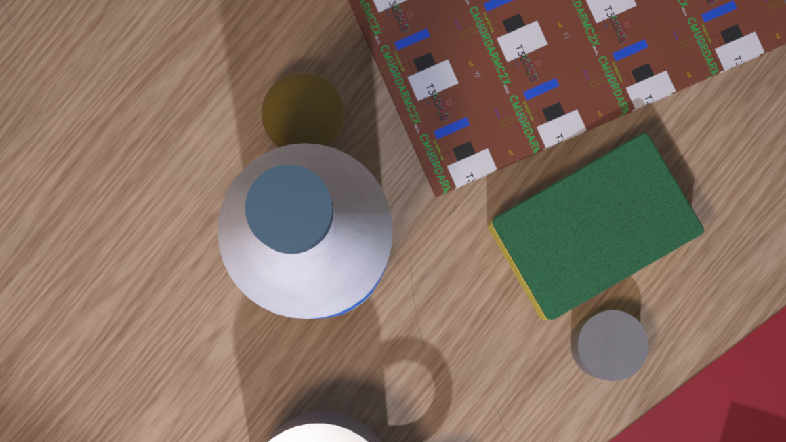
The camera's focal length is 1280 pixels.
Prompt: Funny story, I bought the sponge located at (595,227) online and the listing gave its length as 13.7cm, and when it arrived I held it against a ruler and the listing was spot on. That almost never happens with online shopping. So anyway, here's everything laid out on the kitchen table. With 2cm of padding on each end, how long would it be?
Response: 17.7cm

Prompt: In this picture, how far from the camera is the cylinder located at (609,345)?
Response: 94.5cm

